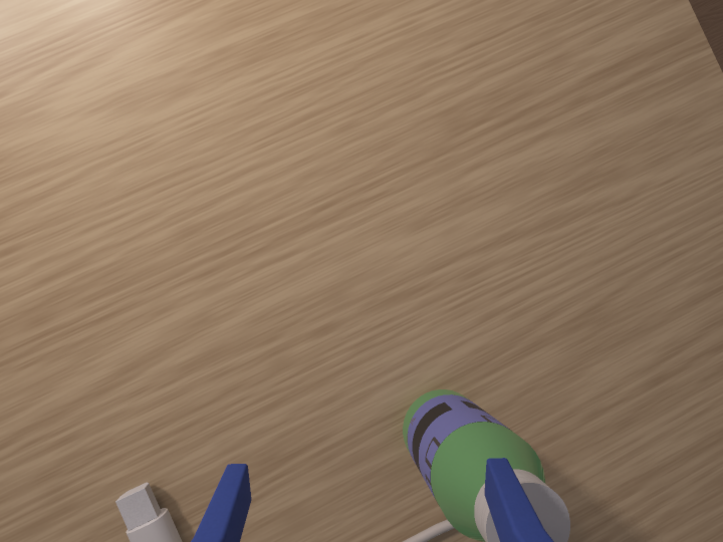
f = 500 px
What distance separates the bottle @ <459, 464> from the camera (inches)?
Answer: About 7.9 inches.
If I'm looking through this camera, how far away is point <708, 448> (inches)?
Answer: 12 inches from the camera.
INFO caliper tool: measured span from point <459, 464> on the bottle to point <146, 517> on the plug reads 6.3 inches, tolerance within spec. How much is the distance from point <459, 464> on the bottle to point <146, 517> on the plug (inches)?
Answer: Using the given value, 6.3 inches.
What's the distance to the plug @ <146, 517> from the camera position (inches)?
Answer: The camera is 9.6 inches from the plug @ <146, 517>.
